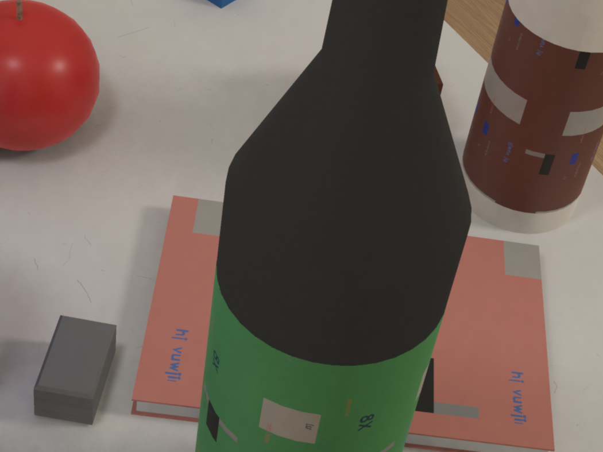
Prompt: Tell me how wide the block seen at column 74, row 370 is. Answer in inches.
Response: For the block seen at column 74, row 370, the width is 1 inch.

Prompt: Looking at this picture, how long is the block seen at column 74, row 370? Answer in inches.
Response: The true length of the block seen at column 74, row 370, not its pixel size, is 1.7 inches.

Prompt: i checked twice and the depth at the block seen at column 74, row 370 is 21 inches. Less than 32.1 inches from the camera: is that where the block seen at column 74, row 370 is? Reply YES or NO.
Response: YES

